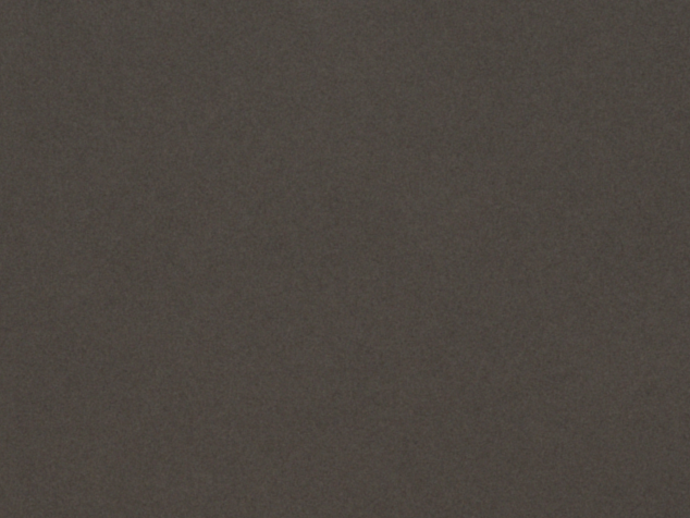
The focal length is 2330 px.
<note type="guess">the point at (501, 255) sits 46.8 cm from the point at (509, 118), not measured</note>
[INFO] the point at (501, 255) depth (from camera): 70.1 cm
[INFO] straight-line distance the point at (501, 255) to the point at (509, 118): 4.6 cm
